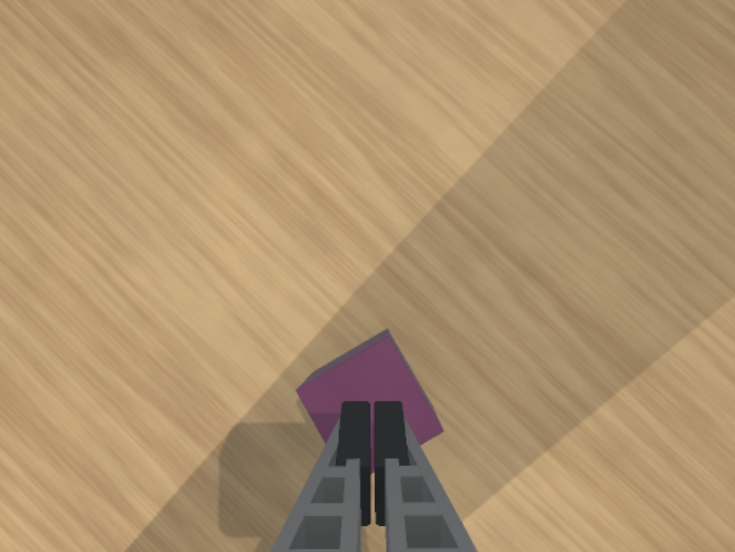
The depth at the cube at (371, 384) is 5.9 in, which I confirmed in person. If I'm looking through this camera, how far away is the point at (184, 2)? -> 7.9 in
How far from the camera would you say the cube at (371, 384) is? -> 5.9 in
